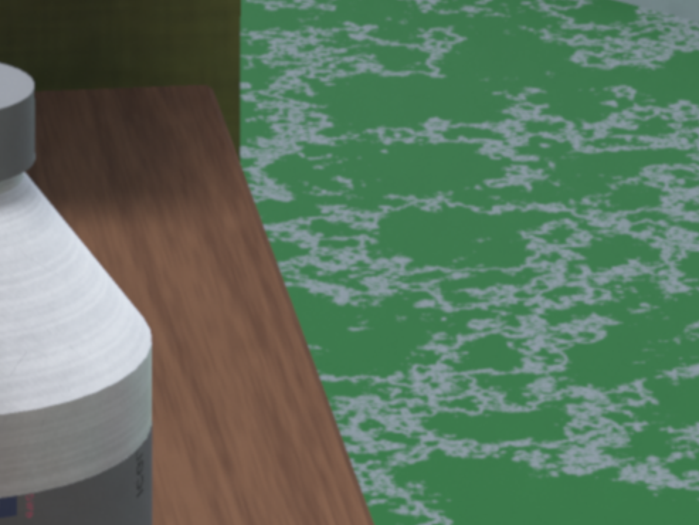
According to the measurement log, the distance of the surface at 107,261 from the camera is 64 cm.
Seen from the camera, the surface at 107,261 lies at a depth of 64 cm.
